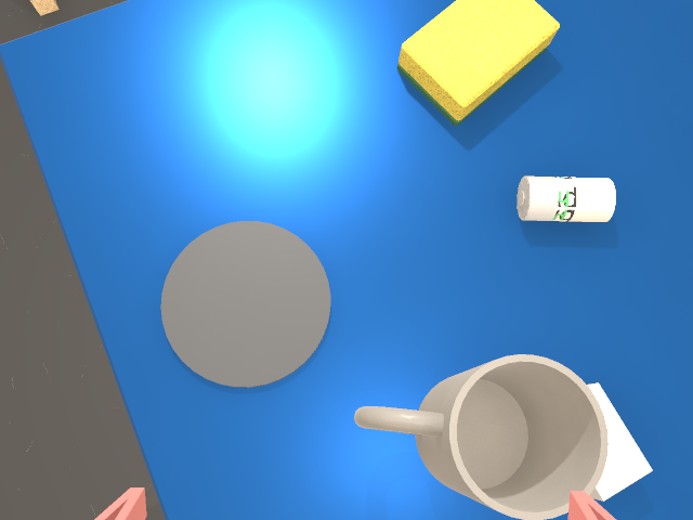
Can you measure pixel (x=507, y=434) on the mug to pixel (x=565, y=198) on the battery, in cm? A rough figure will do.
14 cm

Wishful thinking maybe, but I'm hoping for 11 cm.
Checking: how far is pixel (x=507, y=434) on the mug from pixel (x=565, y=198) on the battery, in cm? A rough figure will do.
14 cm

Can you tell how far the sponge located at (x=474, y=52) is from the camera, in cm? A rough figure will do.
39 cm

